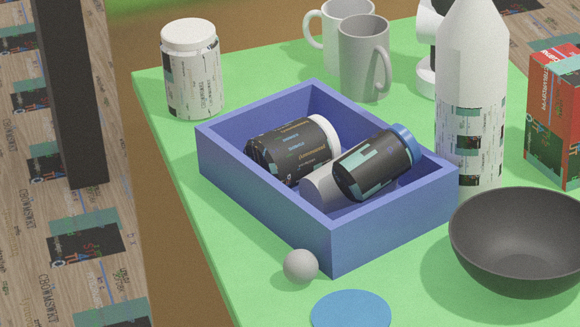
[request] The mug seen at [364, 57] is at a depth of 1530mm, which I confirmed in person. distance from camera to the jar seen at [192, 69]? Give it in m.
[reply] 1.5
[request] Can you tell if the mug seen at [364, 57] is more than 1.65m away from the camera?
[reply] No
